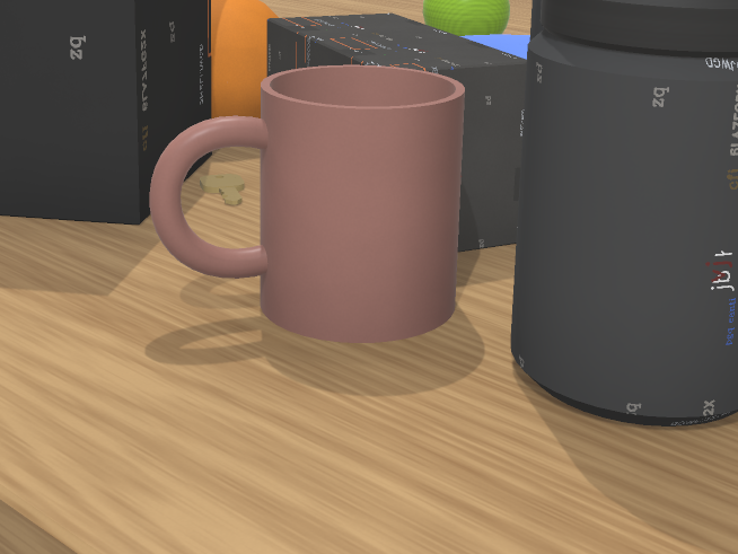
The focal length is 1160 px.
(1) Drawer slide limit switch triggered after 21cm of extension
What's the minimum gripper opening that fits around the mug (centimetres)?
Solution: 9.9cm.
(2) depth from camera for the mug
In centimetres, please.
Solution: 35.7cm.
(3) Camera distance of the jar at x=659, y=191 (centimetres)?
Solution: 30cm.
